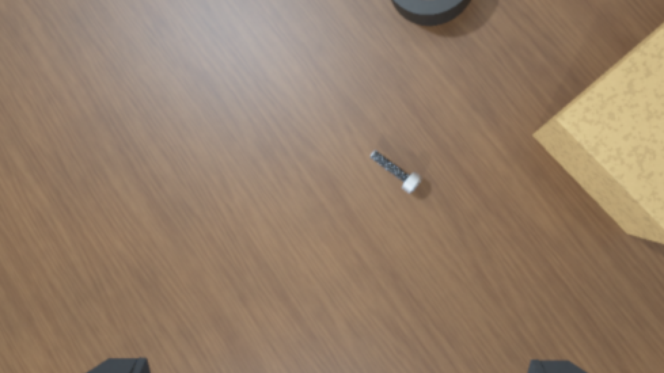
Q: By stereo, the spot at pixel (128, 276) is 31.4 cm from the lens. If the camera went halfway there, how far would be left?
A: 15.7 cm
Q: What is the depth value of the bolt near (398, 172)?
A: 26.5 cm
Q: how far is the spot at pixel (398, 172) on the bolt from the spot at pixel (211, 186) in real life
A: 11.4 cm
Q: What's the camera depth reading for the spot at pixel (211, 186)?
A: 30 cm
